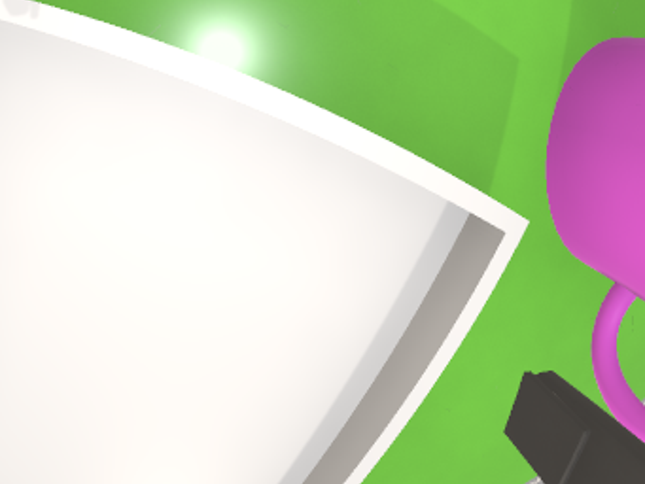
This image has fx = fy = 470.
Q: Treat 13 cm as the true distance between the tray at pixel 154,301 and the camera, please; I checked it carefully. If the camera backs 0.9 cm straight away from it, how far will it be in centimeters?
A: 13.9
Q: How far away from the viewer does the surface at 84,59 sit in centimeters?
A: 10.4
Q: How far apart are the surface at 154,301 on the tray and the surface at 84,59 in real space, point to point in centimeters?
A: 7.1
